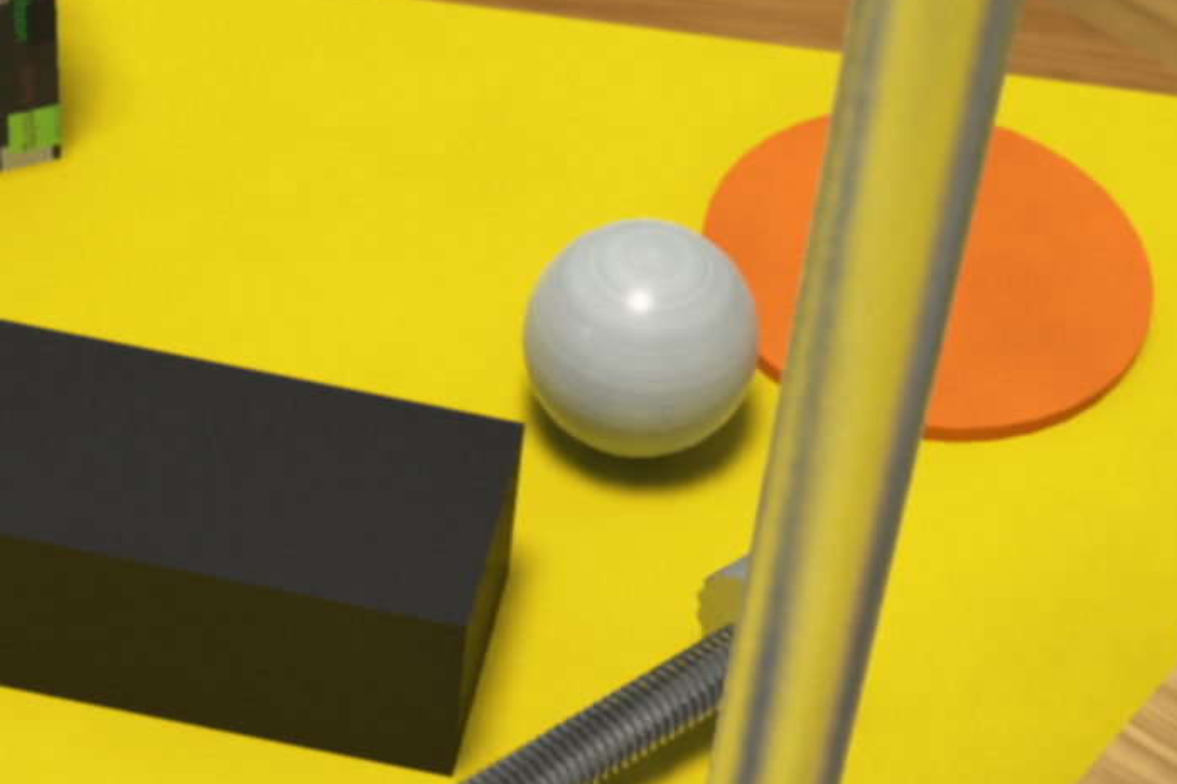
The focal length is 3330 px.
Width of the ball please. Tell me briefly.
roughly 4.2 cm
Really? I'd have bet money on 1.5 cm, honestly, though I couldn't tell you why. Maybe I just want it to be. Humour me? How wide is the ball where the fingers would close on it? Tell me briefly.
4.2 cm
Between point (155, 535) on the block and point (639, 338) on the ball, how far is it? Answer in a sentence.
It's about 9.4 cm.
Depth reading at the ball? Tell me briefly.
Approximately 57.6 cm.
